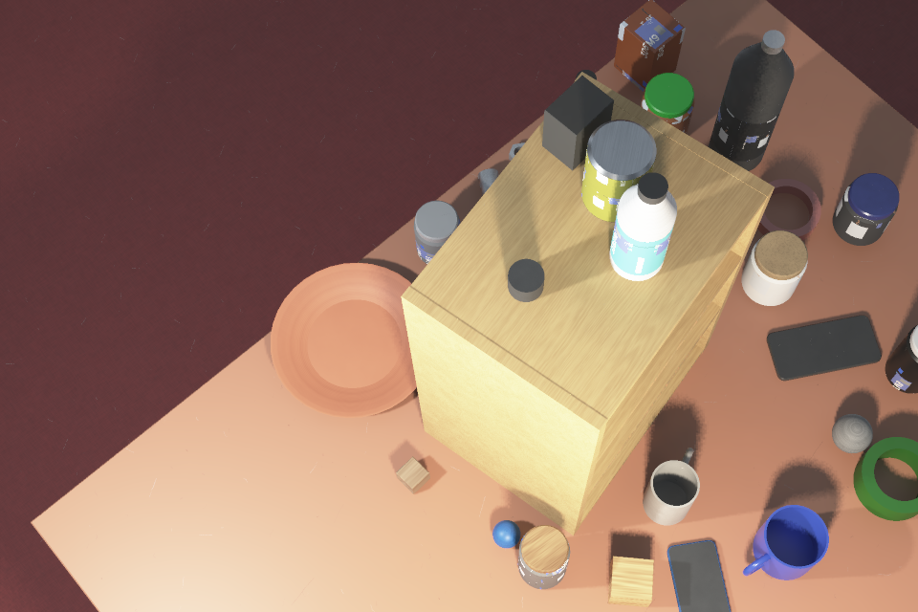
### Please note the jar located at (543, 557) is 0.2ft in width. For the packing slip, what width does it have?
0.2ft

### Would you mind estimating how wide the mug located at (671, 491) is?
0.2ft

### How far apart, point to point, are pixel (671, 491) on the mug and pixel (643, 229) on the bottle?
2ft

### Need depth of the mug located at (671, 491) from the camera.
5.7ft

